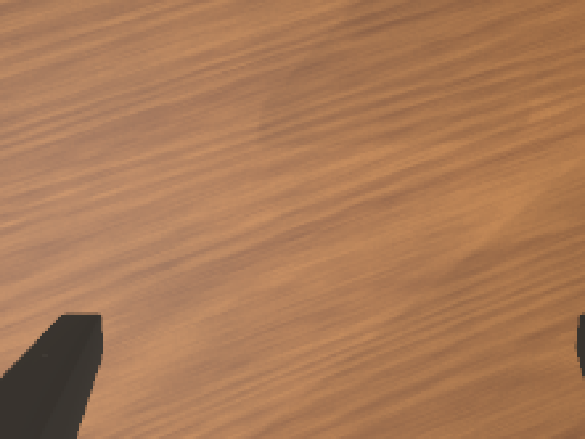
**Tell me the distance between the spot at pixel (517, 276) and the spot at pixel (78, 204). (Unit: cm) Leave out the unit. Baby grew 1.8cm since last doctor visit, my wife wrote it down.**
8.2

